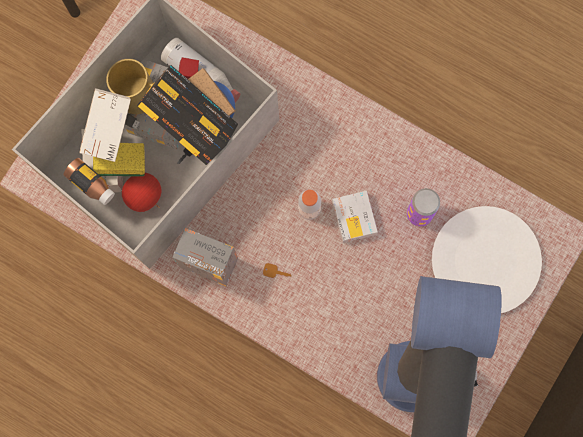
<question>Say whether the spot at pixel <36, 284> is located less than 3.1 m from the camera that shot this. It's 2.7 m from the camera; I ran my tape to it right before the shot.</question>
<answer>Yes</answer>
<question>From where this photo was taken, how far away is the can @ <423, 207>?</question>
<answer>The depth is 2 m.</answer>
